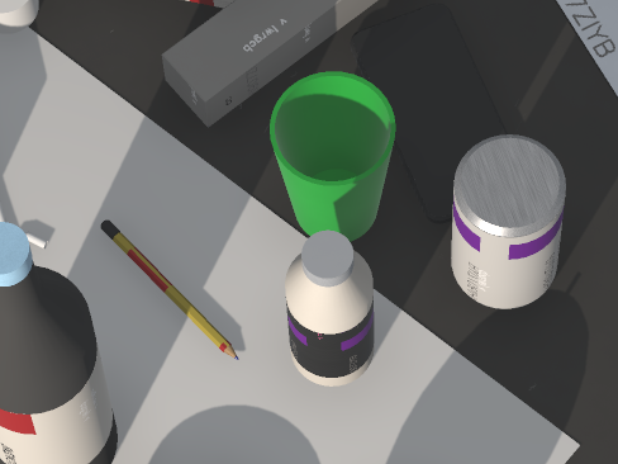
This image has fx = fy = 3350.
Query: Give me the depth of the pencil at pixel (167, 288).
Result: That's 207 cm.
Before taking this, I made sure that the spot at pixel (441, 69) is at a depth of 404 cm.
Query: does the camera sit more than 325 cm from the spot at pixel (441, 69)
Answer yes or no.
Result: yes
